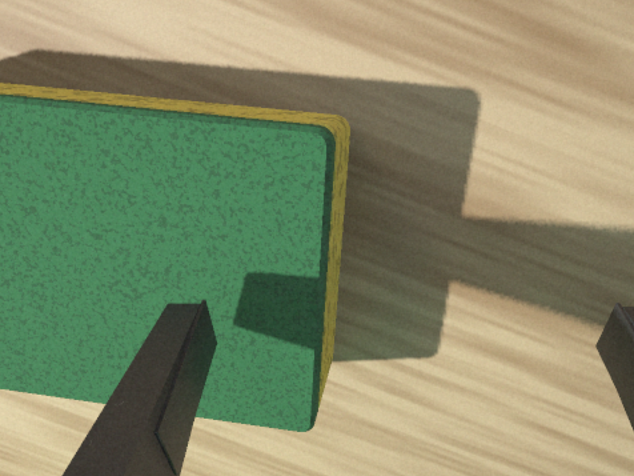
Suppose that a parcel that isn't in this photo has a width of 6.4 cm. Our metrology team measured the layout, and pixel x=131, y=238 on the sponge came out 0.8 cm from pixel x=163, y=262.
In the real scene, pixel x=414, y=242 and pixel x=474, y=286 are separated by 2 cm, point to point.
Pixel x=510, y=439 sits 13.9 cm from the camera.
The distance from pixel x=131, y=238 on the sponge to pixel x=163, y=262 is 0.8 cm.
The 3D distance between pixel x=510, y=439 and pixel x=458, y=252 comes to 6.2 cm.
